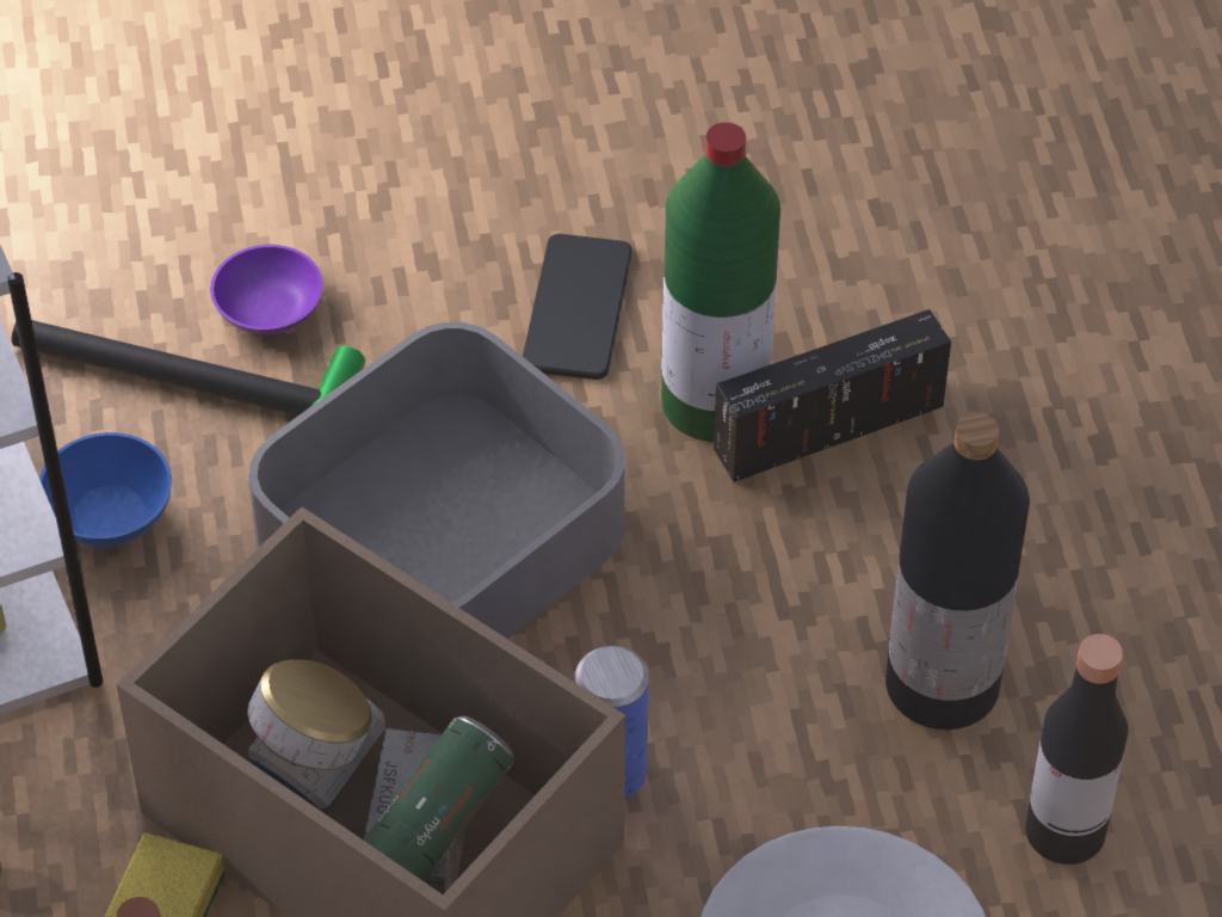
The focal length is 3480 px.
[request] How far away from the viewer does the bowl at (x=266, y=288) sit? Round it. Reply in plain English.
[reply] Looks like 2.9 meters.
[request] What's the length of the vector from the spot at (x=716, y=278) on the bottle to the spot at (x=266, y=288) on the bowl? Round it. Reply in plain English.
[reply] 0.4 meters or so.
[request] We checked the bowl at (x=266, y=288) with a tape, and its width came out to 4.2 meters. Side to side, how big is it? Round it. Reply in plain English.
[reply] 4.2 meters can't be right. It looks like about 0.1 meters.
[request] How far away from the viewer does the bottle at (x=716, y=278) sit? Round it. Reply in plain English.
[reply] Roughly 2.7 meters from the viewpoint.
